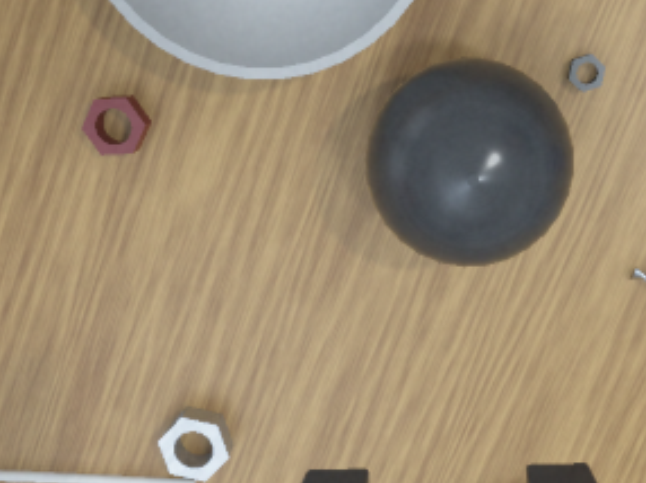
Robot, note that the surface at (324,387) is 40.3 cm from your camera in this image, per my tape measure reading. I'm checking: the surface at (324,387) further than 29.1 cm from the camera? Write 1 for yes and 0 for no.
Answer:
1
